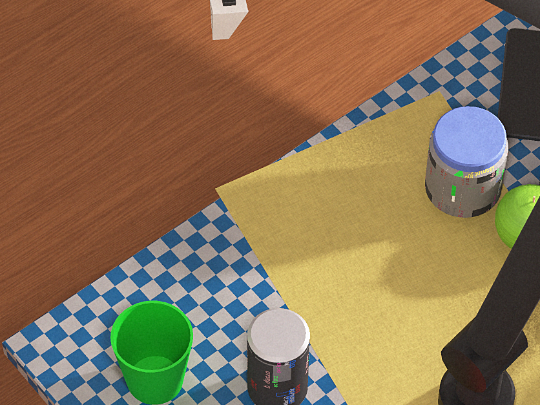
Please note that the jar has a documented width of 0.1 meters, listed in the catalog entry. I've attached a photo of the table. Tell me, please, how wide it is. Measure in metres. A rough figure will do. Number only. 0.1
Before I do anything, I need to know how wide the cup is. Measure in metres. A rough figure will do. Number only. 0.1
